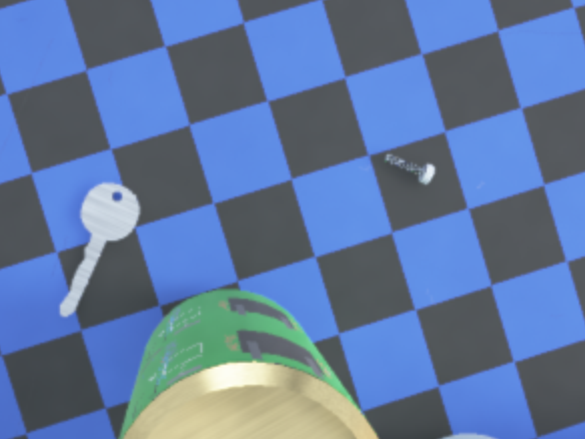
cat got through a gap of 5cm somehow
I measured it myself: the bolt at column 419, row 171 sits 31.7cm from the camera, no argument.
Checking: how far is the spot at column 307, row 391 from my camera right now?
It's 18.8cm away.

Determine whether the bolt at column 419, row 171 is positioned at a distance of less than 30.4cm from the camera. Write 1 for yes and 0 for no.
0

